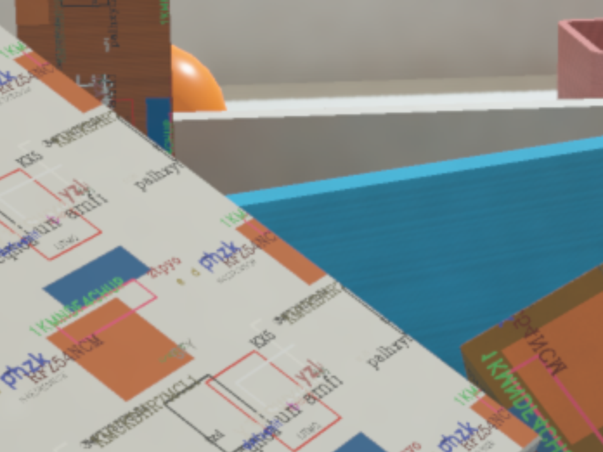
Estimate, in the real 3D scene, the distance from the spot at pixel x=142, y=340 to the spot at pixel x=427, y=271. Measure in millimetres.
approx 308 millimetres
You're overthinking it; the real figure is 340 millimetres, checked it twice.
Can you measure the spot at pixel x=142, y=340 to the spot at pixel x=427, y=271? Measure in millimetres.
I get 340 millimetres.
